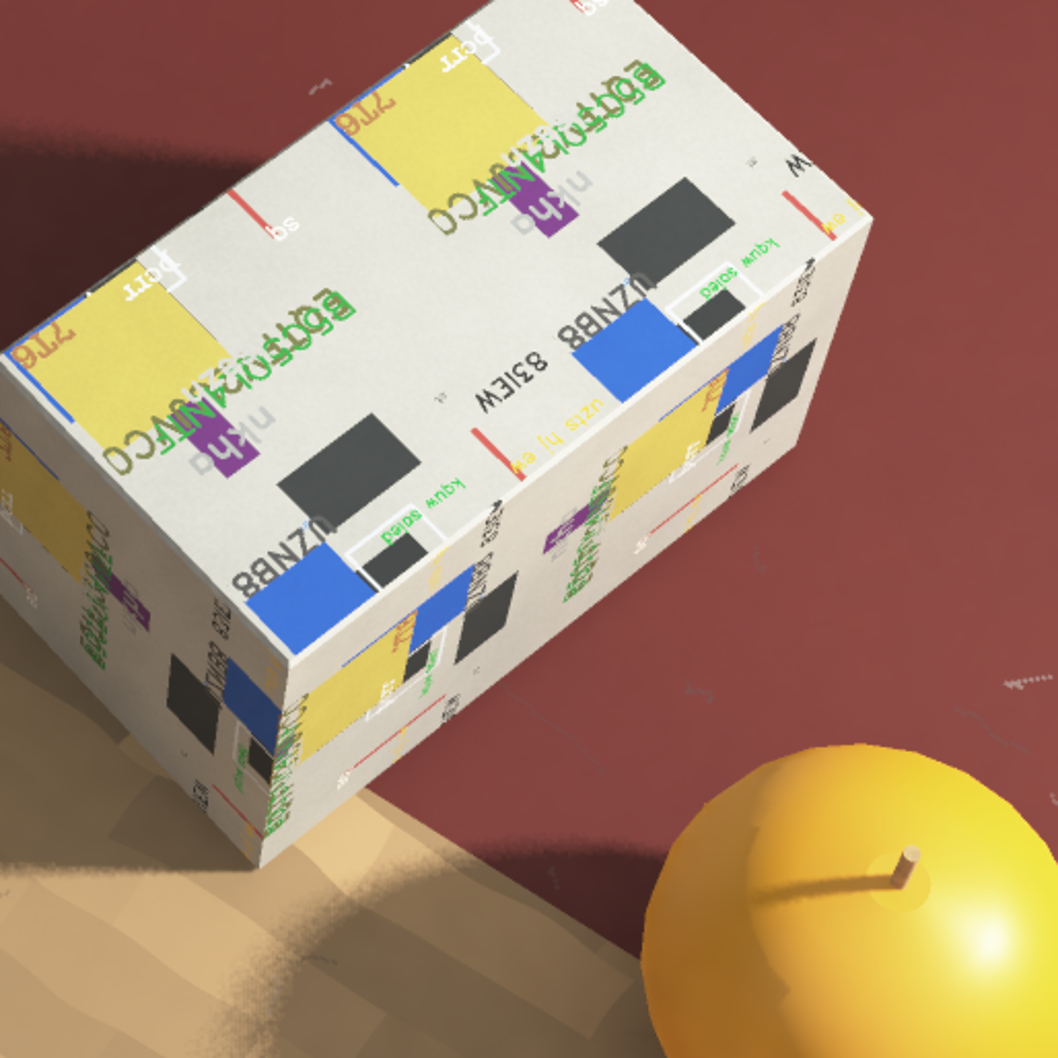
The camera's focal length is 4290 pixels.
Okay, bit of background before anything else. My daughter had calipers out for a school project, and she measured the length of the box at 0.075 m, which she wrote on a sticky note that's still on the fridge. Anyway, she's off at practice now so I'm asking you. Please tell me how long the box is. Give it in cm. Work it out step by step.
Real span ≈ 7.5 cm (from the question)
No estimate is needed, so the answer is 7.5 cm.
